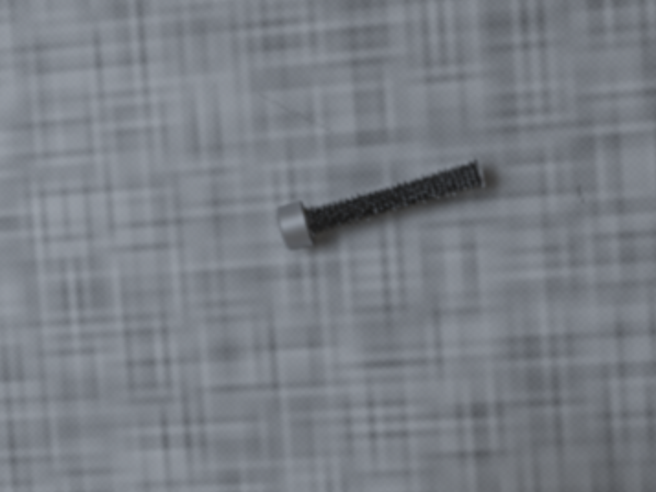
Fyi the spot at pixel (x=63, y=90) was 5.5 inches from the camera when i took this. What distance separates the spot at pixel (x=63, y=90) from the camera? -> 5.5 inches
